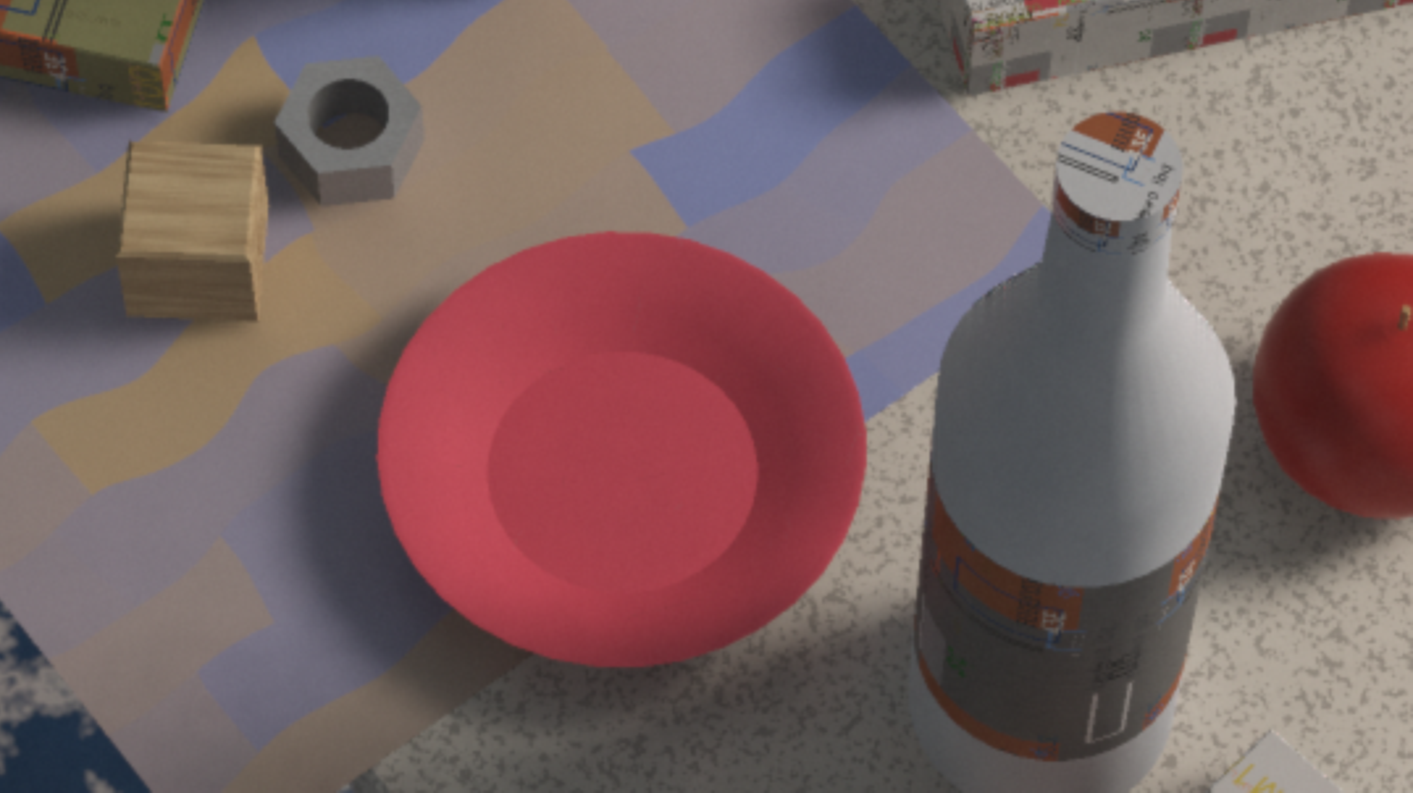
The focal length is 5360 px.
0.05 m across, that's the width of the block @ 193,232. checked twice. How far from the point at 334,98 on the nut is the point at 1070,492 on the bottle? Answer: about 0.42 m
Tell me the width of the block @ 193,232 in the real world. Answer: 0.05 m
